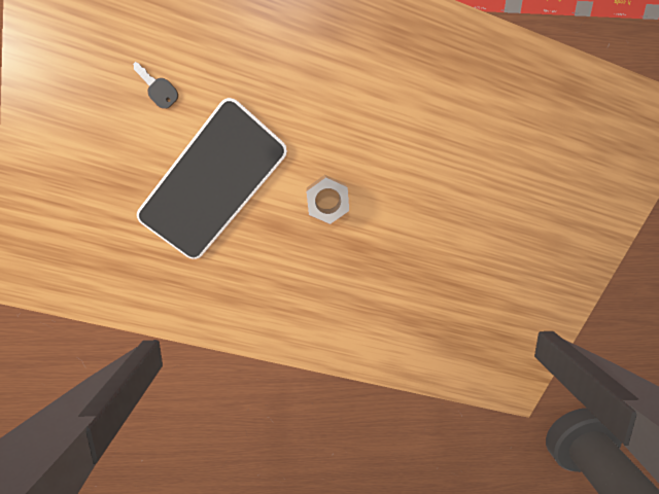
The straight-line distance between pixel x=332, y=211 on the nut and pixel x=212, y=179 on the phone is 11.6 centimetres.
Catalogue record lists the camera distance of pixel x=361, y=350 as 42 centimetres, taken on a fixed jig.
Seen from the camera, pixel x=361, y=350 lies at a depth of 42 centimetres.
